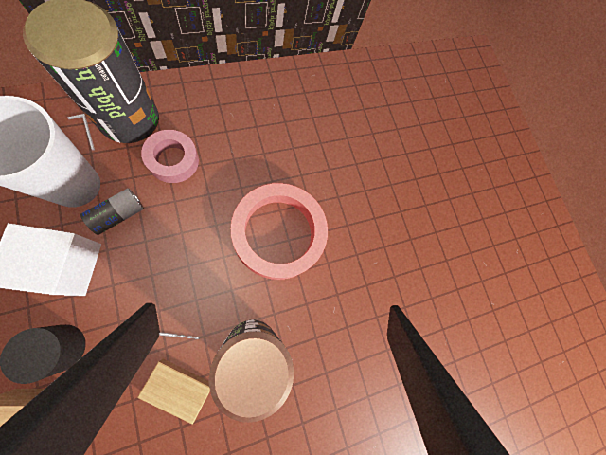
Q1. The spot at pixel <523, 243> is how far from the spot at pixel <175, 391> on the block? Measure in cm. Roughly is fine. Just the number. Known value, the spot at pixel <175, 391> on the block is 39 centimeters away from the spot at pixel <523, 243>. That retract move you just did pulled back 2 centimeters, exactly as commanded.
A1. 39

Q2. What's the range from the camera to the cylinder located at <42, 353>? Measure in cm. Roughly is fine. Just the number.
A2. 22

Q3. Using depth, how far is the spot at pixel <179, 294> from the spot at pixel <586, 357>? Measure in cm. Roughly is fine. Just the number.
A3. 43

